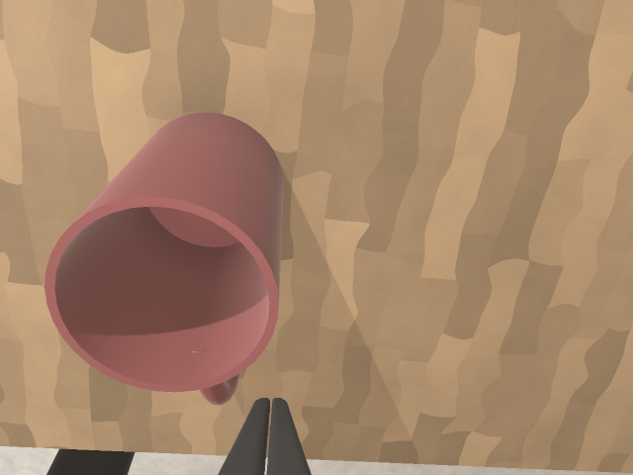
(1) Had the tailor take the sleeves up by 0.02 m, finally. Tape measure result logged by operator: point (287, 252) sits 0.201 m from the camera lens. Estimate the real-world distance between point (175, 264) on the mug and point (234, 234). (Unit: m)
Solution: 0.074
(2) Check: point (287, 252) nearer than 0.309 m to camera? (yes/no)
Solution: Yes
